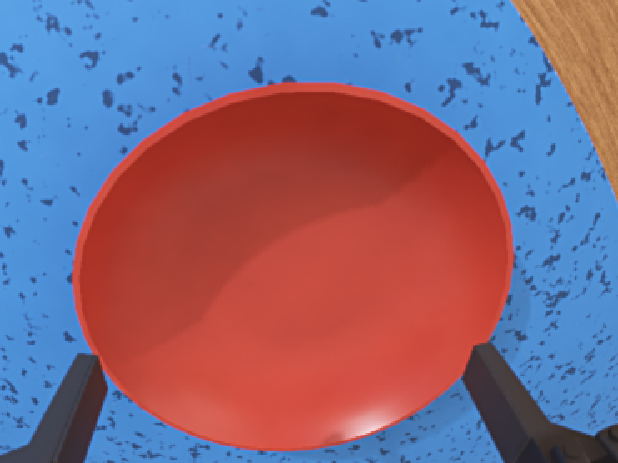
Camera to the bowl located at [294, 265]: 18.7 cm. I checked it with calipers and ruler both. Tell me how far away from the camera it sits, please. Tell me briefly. No need to estimate: it's 18.7 cm.
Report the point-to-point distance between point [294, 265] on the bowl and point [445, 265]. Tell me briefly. 6.8 cm
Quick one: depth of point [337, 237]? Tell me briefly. That's 18.3 cm.
